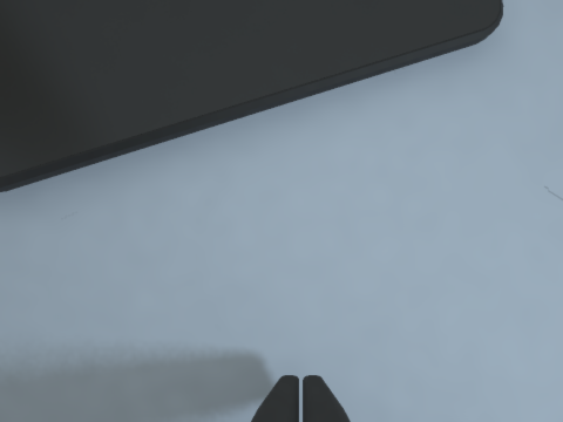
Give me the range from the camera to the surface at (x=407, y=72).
Roughly 167 millimetres from the viewpoint.

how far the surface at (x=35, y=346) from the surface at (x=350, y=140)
About 96 millimetres, straight-line.

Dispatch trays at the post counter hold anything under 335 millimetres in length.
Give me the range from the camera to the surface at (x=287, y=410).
Around 126 millimetres.

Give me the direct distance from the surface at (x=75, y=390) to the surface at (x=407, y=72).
About 122 millimetres apart.

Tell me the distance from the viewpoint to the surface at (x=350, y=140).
About 163 millimetres.

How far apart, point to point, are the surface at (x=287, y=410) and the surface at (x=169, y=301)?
Around 44 millimetres.

